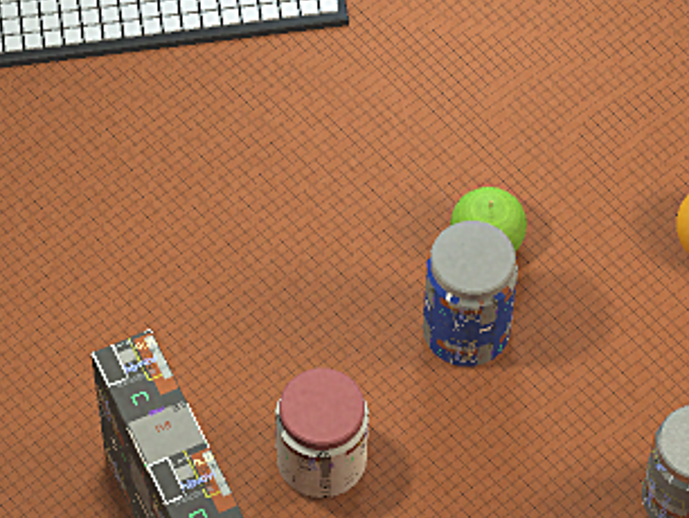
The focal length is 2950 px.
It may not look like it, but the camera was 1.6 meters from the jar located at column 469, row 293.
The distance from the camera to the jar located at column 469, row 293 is 1.6 meters.
